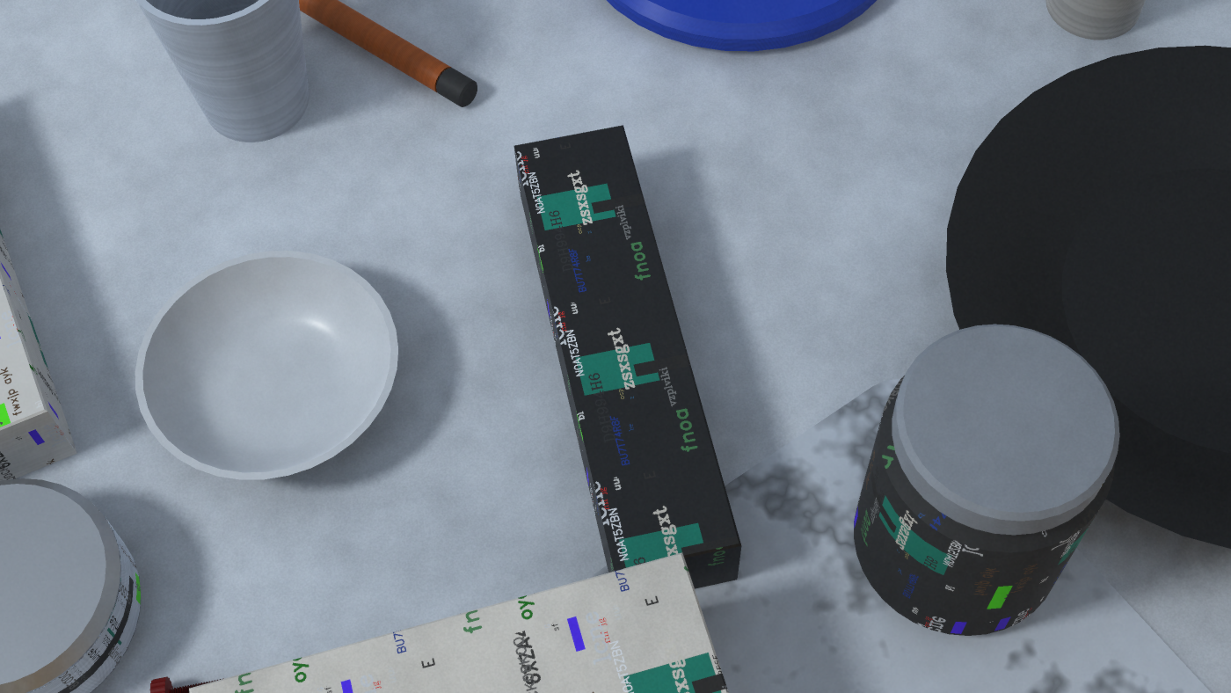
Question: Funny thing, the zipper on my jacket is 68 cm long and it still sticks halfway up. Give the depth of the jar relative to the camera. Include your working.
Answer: True span: about 7.5 cm
Endpoints: (881, 418), (1081, 538)
Span in the image = sqrt((1081 - 881)^2 + (538 - 418)^2) = 233 px
Focal length: about 1590 px
Distance = focal length * true span / span in the image = 1590 * 7.5 / 233 = 51.2 cm
